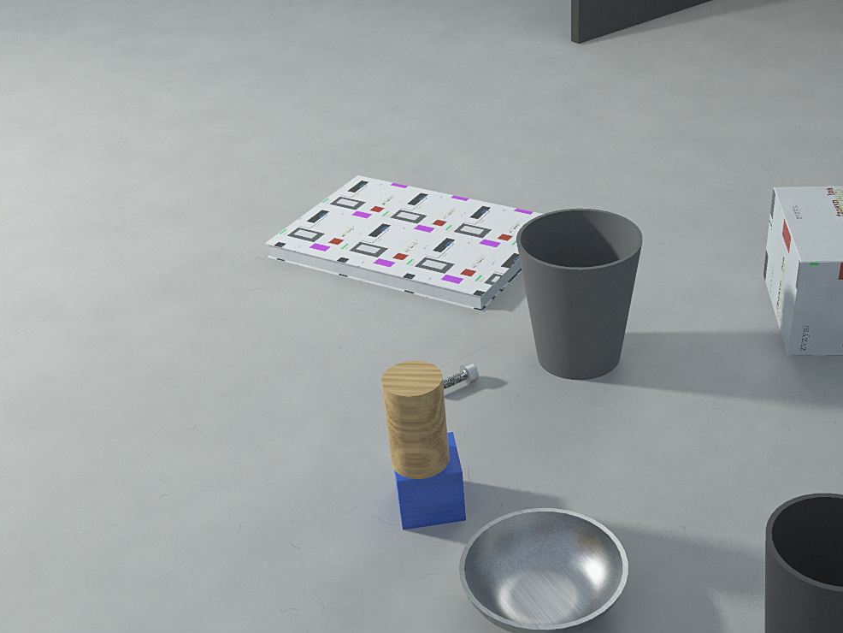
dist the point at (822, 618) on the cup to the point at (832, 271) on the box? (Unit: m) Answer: 0.354
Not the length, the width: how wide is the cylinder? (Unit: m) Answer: 0.035
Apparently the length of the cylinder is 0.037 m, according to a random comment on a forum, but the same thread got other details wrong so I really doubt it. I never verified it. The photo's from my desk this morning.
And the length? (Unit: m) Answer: 0.073
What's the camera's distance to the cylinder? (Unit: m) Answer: 0.672
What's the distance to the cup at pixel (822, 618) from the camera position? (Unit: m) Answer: 0.534
